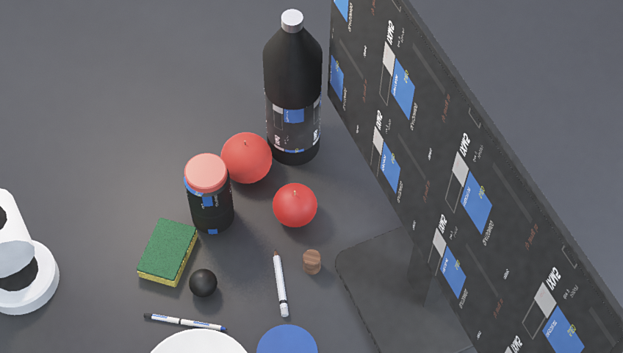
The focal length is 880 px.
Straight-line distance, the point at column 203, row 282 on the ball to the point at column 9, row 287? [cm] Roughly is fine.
approx. 28 centimeters

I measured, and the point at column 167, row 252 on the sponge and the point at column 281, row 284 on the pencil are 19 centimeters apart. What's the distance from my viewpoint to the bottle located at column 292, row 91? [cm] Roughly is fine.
approx. 136 centimeters

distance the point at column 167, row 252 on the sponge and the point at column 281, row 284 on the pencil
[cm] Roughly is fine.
19 centimeters

